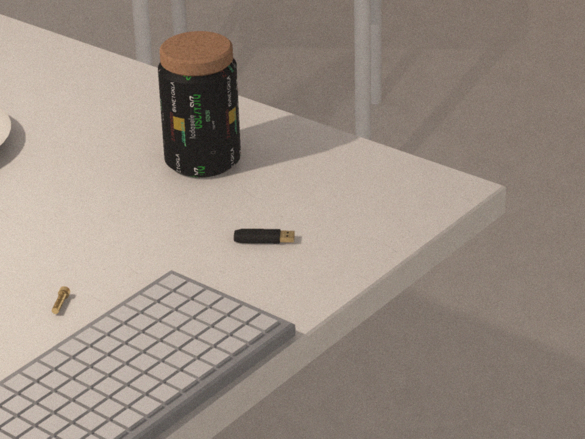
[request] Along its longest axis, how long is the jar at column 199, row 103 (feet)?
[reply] 0.4
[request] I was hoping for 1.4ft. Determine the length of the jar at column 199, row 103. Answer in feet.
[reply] 0.4
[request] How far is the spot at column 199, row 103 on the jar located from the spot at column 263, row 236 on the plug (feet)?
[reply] 0.5
